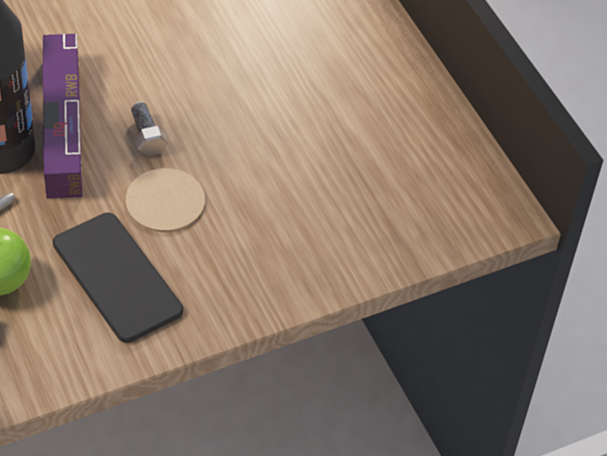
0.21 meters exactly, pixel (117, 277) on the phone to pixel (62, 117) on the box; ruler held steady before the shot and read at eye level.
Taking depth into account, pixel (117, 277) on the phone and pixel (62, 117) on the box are 0.21 meters apart.
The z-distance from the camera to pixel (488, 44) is 1.87 meters.
